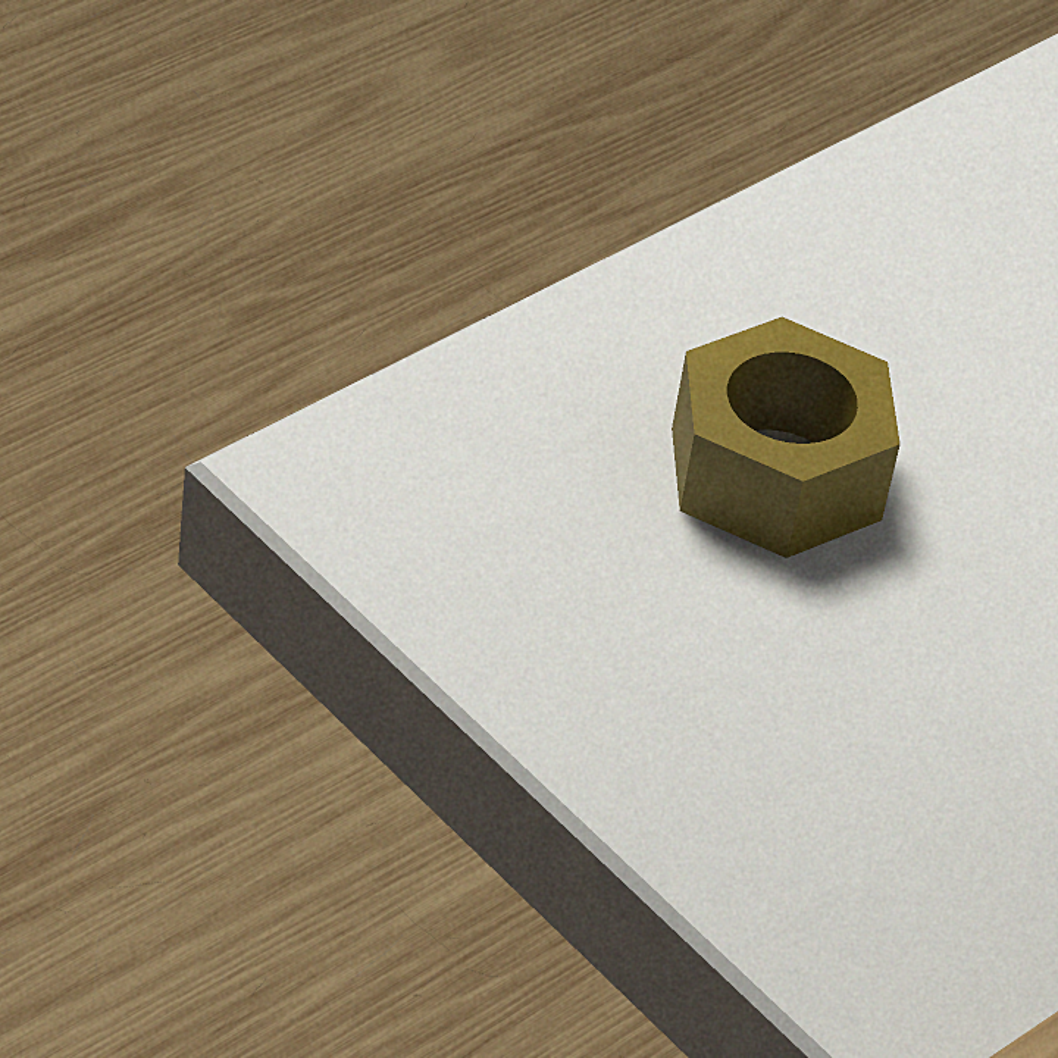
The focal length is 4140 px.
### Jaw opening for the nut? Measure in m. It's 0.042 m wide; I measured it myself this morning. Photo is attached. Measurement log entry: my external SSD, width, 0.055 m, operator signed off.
0.042 m

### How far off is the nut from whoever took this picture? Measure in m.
~0.758 m

